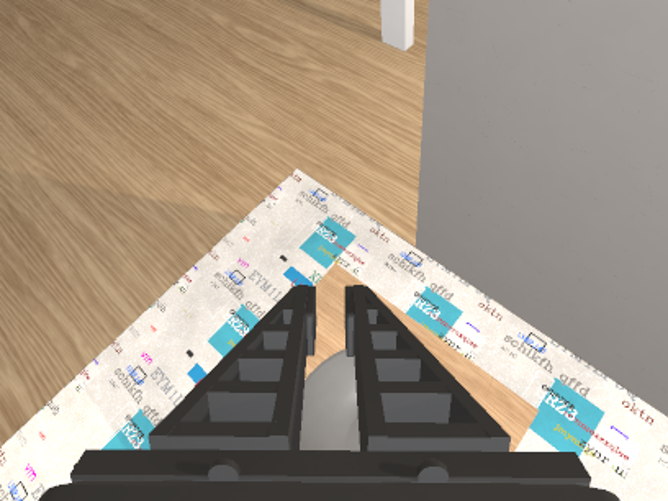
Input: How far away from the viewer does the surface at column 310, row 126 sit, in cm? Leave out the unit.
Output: 171.3
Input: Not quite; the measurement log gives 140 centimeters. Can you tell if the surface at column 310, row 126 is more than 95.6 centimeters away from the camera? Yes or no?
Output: Yes.
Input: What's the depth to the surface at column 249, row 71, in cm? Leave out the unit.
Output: 156.4
